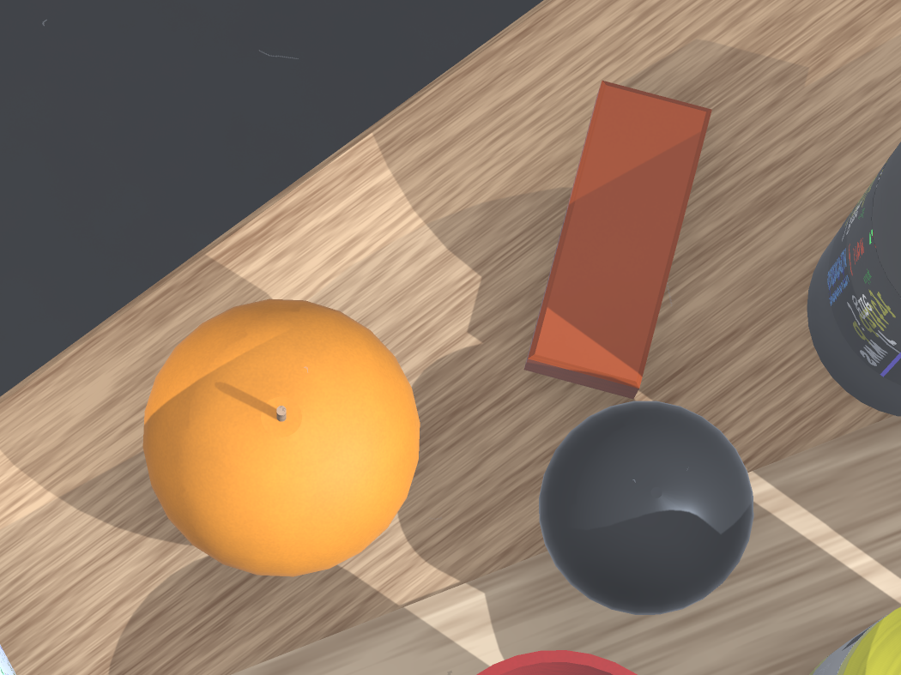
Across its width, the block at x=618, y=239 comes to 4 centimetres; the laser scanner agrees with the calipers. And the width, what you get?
4 centimetres

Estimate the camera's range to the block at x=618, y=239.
128.5 centimetres

